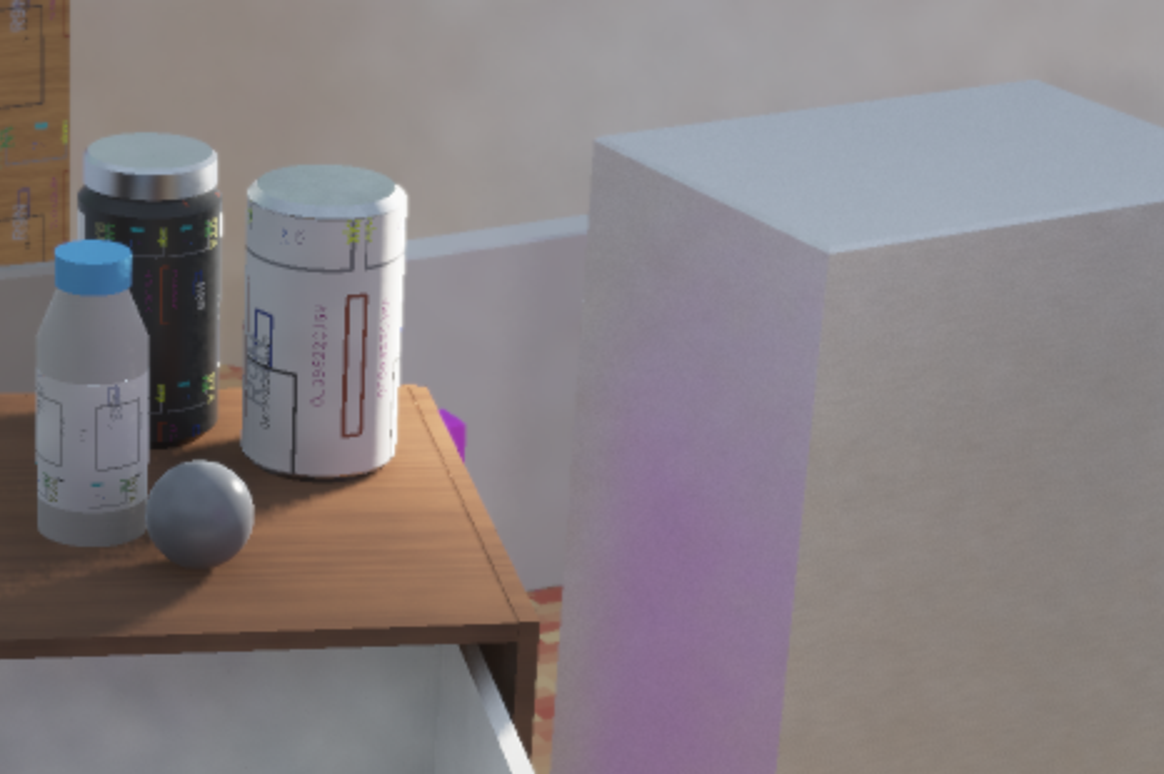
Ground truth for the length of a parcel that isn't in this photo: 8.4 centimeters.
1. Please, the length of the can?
Estimated 13 centimeters.
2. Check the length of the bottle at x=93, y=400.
It's about 12 centimeters long.
